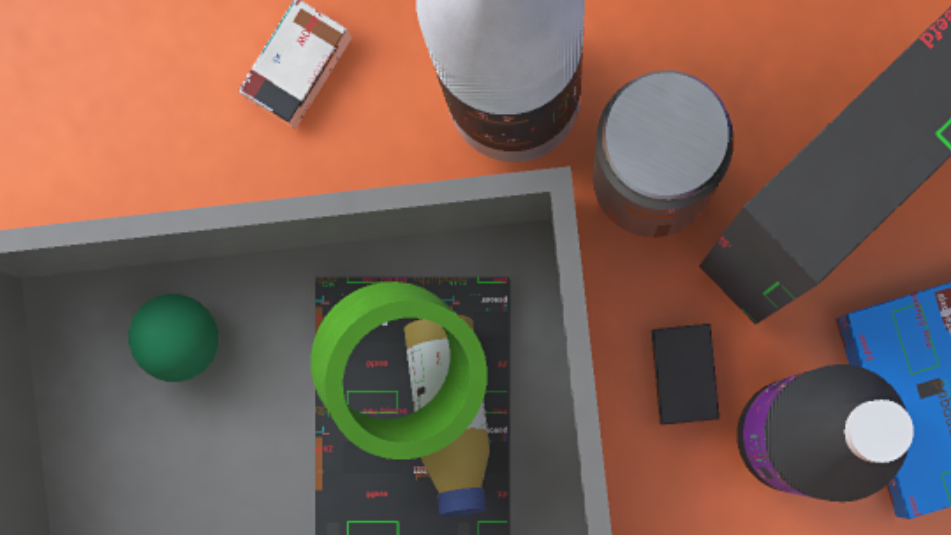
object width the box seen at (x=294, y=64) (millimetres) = 43
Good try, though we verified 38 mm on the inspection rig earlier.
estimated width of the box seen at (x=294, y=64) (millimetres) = 38
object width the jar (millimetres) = 67
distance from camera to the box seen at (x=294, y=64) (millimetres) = 927
